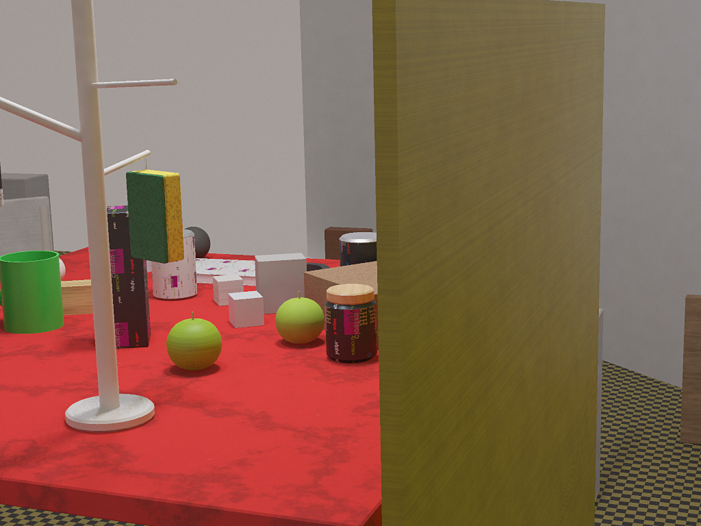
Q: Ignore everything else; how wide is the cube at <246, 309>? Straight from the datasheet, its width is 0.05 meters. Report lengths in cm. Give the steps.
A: Real span = 5.0 cm (from the question)
There's nothing to calculate: the width is 5.0 cm.
